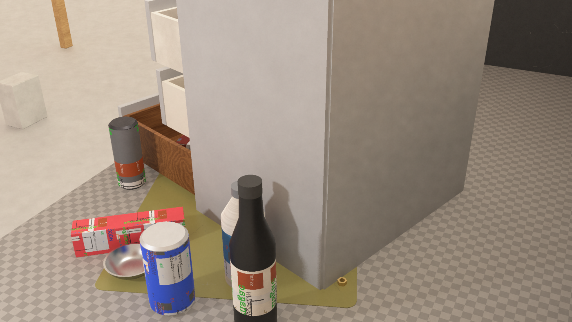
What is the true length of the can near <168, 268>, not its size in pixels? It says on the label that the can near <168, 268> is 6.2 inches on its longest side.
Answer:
6.2 inches
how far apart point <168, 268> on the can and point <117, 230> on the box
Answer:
9 inches
